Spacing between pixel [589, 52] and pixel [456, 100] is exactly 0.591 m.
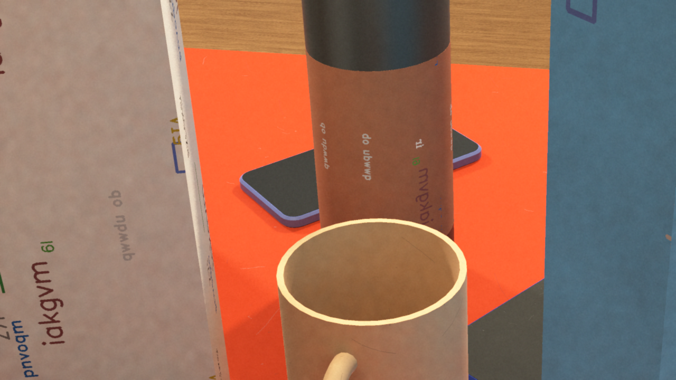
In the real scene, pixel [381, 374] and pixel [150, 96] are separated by 0.16 m, point to point.
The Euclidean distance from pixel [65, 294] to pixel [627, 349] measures 0.266 m.
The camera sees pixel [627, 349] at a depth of 0.401 m.
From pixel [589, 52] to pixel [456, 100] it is 0.591 m.
